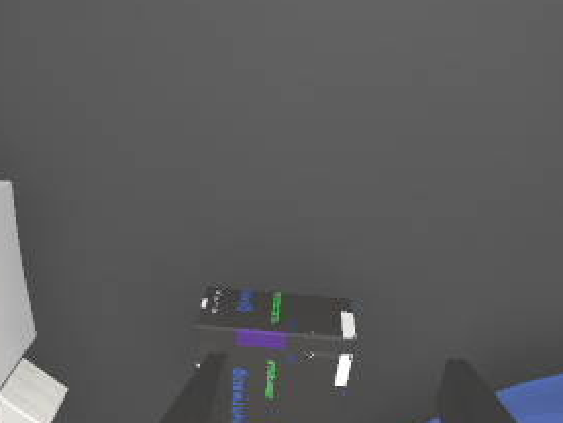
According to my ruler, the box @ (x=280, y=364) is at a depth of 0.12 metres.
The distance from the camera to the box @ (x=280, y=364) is 0.12 metres.
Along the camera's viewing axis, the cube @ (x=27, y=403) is 0.14 metres out.
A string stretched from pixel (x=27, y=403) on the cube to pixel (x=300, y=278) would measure 0.11 metres.
